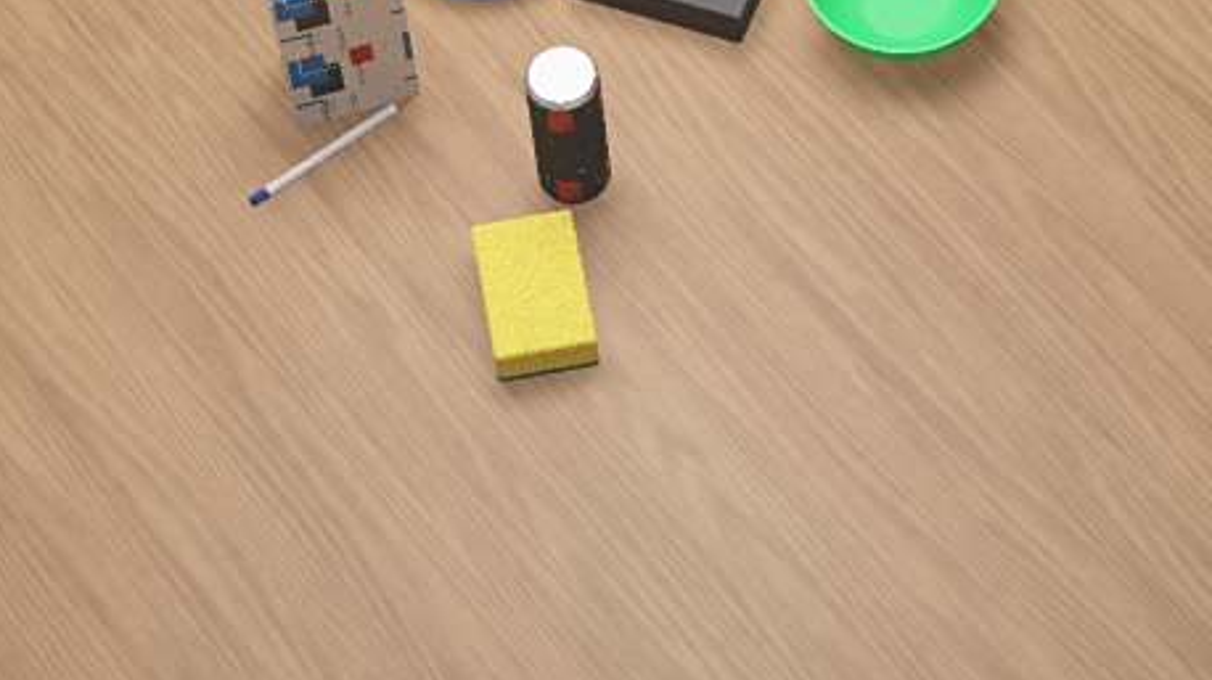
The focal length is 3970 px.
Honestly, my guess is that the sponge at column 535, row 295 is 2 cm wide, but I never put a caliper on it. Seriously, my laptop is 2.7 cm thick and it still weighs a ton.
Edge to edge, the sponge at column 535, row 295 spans 7 cm.
